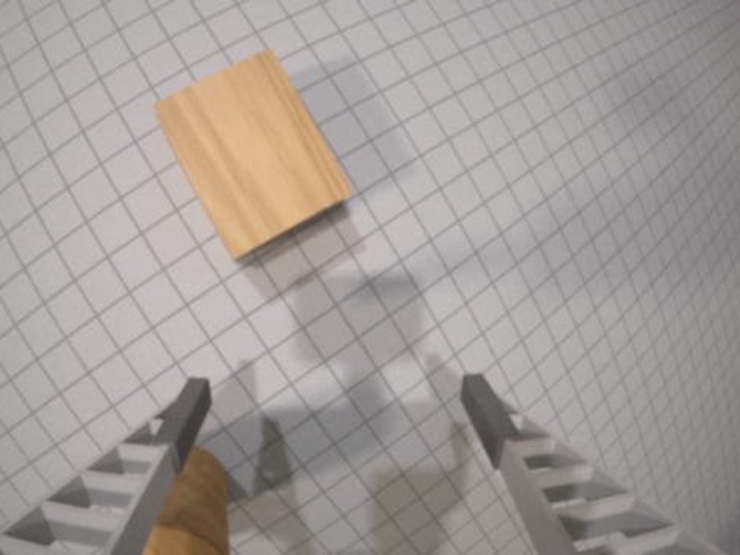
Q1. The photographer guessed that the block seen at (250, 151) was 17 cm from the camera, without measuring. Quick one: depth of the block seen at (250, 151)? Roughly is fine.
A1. approximately 15 cm

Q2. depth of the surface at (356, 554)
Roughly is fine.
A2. approximately 20 cm

